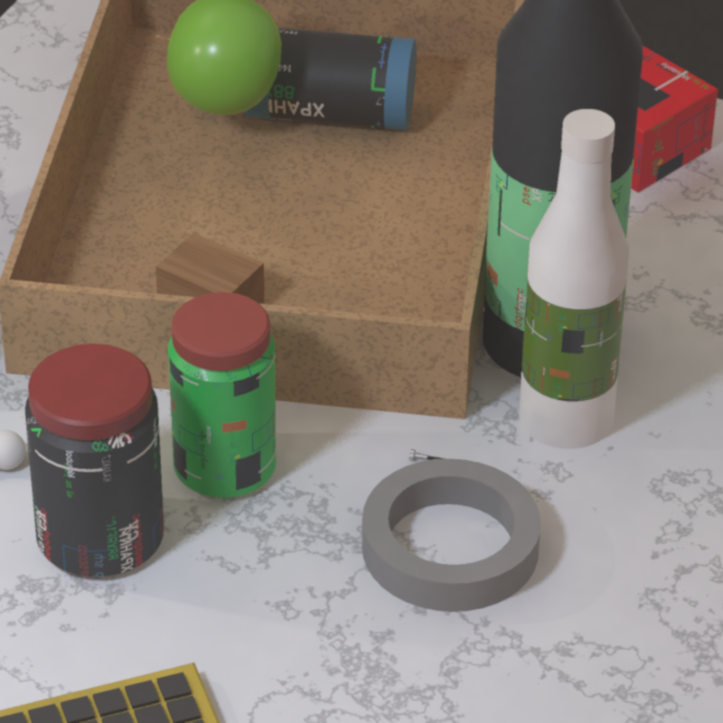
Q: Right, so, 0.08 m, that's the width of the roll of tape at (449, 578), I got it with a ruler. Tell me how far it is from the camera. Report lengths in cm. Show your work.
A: True span = 8.0 cm, as given
Edges: (362, 528), (539, 541)
Apparent span = √((539 - 362)² + (541 - 528)²) = 177 px
Focal length ≈ 2900 px
Depth = focal length · true span / apparent span = 2900 · 8.0 / 177 = 131.1 cm
